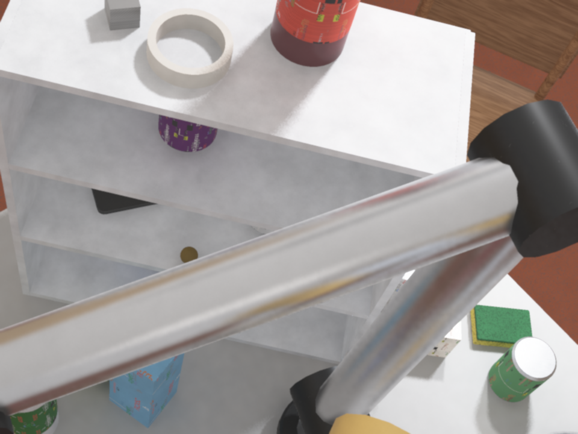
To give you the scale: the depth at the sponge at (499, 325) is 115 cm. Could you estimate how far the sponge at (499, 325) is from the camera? 115 cm from the camera.
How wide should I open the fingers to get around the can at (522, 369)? 5.4 cm
